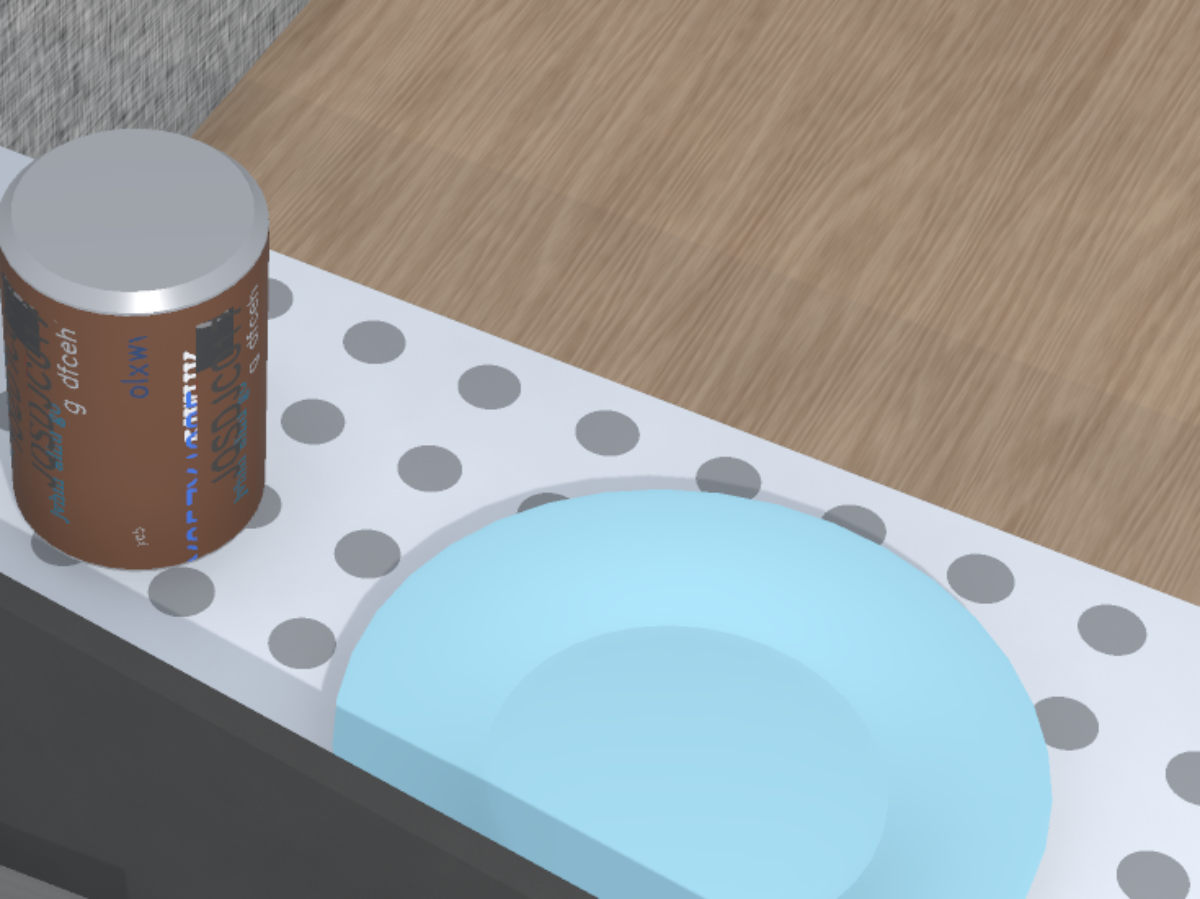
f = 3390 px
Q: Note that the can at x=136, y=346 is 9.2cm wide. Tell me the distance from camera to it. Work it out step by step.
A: Real size = 9.2 cm (given)
Endpoints: (5, 349), (266, 349)
Size in pixels = 266 − 5 = 261 px
Distance from the camera = focal length × real size ÷ size in pixels = 3390 × 9.2 ÷ 261 = 119.5 cm
